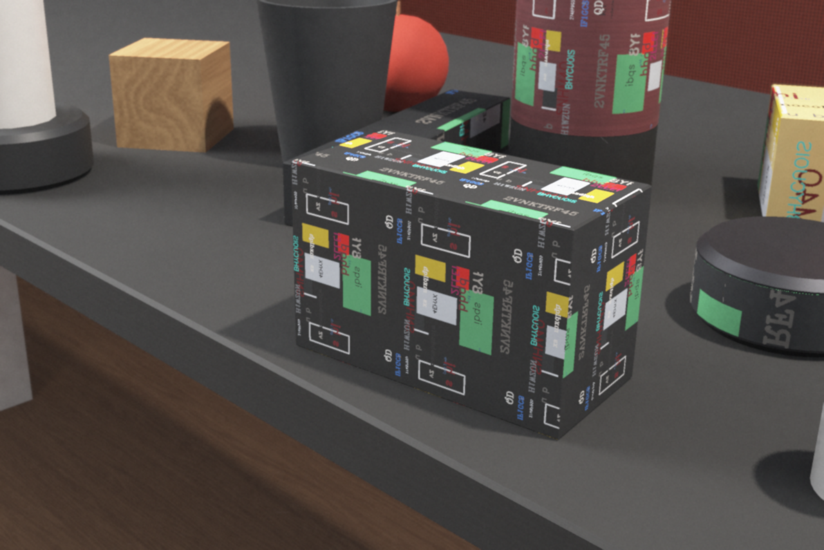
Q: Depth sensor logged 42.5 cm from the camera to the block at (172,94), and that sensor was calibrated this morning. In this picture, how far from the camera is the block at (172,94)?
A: 42.5 cm
